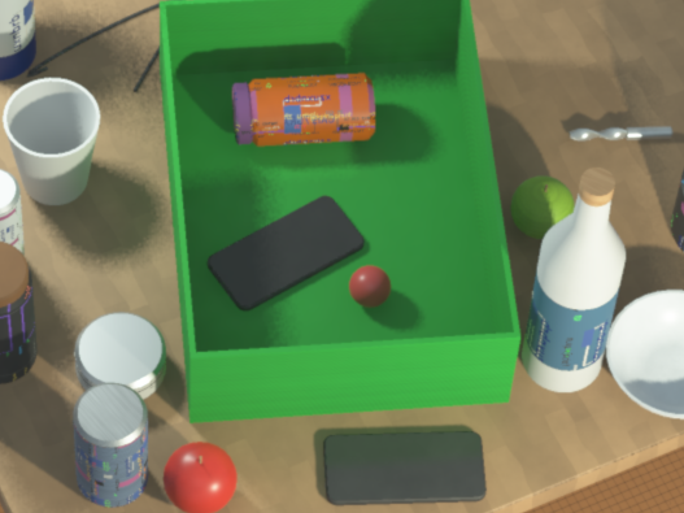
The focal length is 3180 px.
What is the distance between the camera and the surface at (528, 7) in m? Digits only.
3.2

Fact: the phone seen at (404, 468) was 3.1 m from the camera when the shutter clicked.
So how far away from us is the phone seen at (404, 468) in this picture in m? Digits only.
3.1

